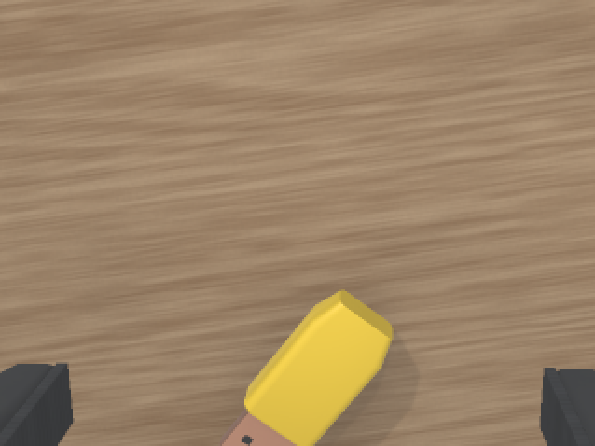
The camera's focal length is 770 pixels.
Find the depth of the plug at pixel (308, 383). about 15 centimetres
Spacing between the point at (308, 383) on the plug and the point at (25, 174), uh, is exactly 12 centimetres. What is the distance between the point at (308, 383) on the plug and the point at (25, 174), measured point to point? 12 centimetres
